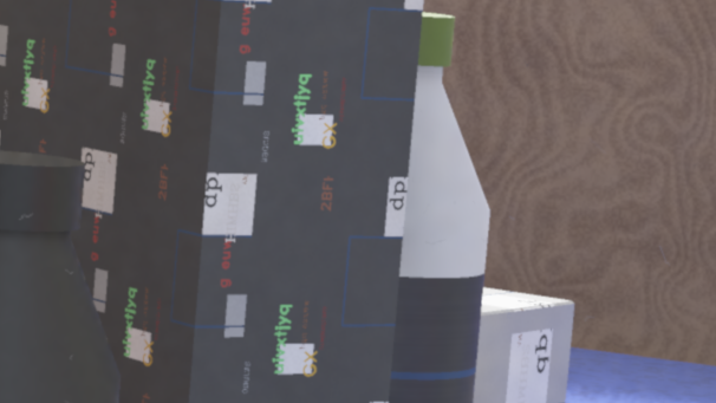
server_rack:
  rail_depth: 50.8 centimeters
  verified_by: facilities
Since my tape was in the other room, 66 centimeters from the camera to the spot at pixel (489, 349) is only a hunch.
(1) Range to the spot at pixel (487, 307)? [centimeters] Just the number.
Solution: 108.8
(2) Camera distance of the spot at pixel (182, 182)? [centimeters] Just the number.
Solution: 86
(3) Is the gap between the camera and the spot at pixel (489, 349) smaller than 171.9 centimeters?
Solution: yep
